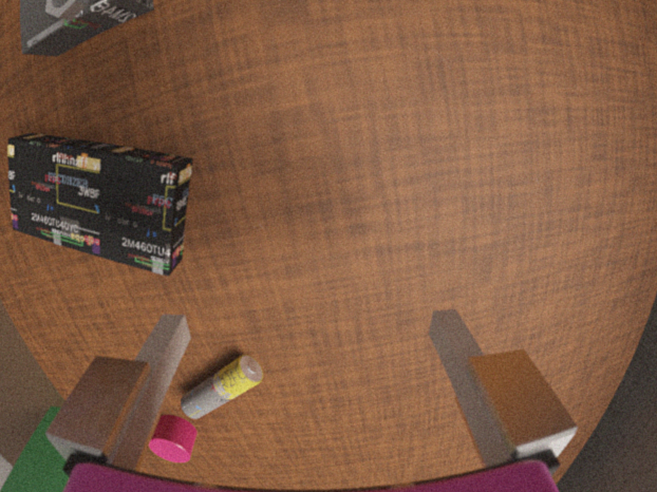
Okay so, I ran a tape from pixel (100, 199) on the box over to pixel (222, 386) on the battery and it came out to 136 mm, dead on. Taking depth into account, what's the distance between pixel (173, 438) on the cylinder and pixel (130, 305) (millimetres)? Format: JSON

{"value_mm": 118}

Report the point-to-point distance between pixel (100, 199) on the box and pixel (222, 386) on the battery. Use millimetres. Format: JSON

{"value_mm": 136}

